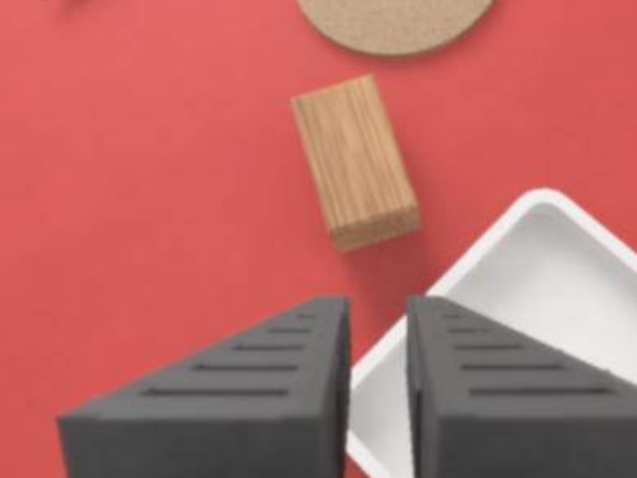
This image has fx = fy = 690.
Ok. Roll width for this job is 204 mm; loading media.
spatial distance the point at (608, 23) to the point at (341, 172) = 146 mm
